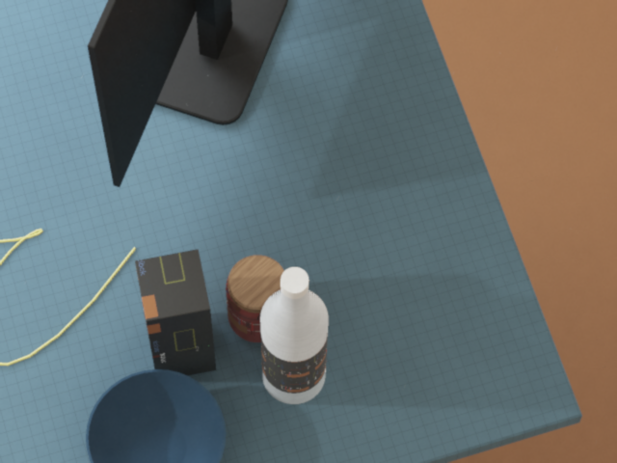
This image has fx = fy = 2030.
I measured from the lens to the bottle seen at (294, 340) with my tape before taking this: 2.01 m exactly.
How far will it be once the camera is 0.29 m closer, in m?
1.72 m
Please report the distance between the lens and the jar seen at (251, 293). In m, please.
2.12 m
